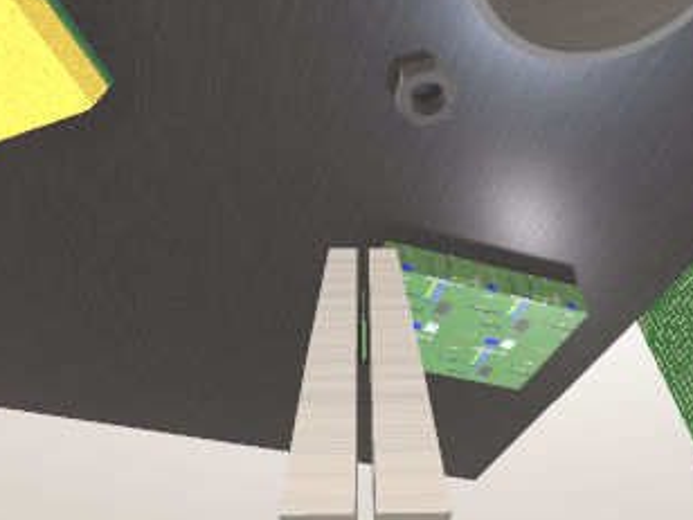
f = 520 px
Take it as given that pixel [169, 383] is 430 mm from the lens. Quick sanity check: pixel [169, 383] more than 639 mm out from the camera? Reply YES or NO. NO
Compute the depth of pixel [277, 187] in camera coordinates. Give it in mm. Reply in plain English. 282 mm.
